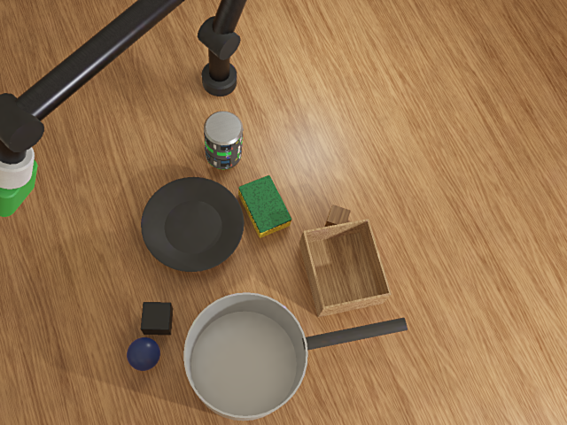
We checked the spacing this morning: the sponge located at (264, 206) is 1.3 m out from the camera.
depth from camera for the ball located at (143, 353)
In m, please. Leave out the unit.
1.137

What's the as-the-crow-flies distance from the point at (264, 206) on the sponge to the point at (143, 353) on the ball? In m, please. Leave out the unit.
0.389

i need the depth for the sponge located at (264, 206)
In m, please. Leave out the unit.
1.3

